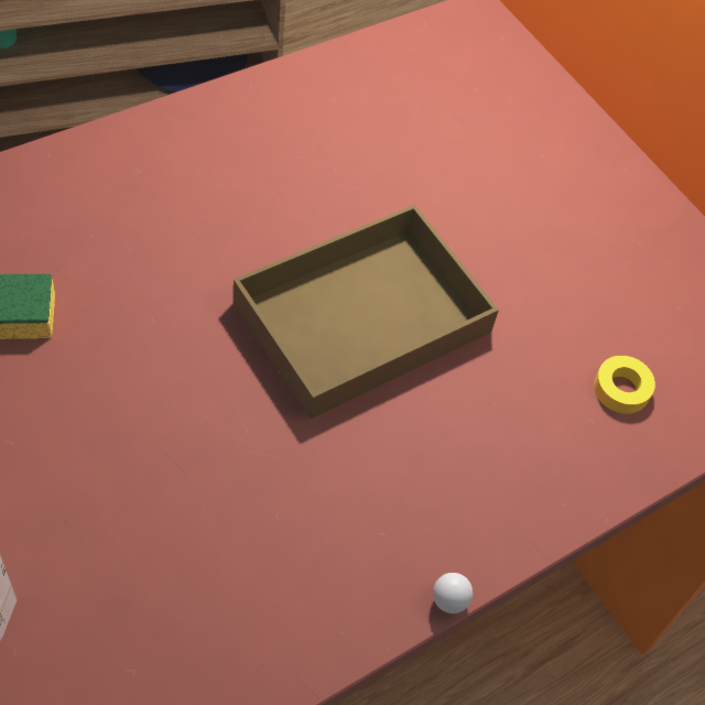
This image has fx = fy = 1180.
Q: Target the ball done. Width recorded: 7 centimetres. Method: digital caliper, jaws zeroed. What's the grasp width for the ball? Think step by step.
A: Real span = 7.0 cm (as stated)
Answer: 7.0 cm
